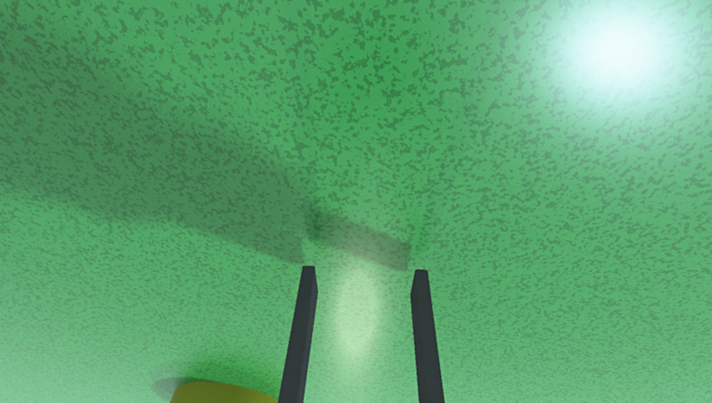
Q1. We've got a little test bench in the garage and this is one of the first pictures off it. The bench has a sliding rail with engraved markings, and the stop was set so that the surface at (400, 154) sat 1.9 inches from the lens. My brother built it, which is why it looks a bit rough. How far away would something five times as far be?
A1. 9.5 inches

